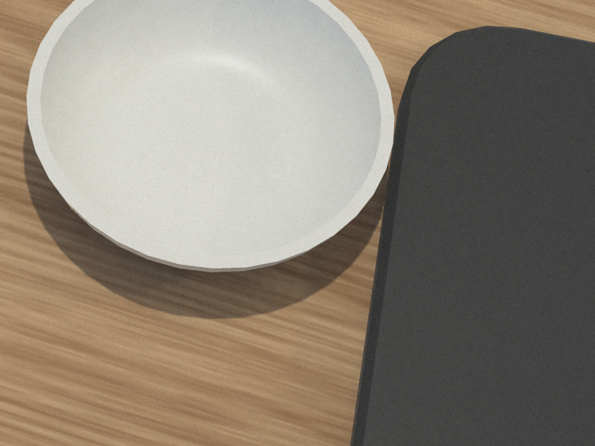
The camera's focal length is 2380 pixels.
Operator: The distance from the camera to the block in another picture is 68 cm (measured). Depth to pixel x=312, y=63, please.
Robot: The depth is 55 cm.
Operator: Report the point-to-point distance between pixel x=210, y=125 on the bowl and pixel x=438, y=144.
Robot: I get 5 cm.
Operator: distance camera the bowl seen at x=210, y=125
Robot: 55 cm, roughly.
